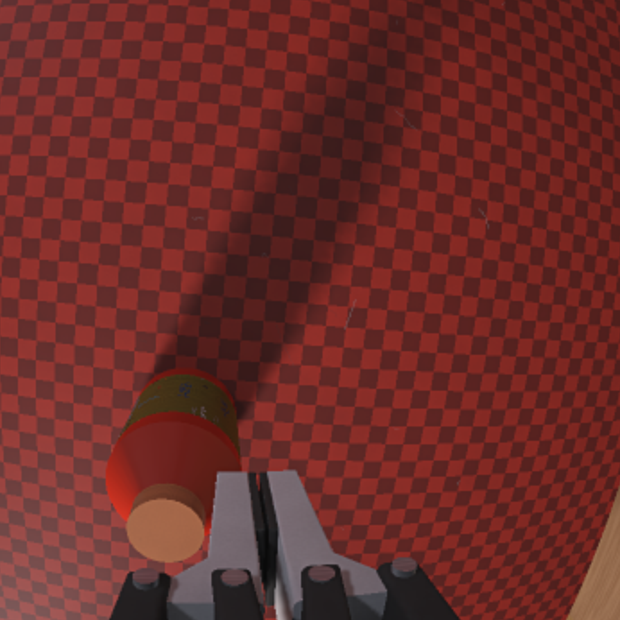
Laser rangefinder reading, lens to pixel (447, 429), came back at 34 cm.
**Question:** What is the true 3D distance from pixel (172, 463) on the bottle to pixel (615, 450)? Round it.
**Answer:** 37 cm

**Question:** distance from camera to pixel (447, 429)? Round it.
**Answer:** It's 34 cm, as stated.

